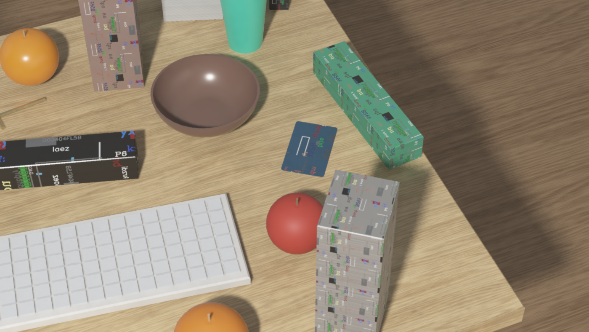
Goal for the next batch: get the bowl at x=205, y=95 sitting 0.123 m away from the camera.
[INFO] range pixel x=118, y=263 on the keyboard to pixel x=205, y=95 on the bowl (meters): 0.295
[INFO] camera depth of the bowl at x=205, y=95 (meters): 1.52
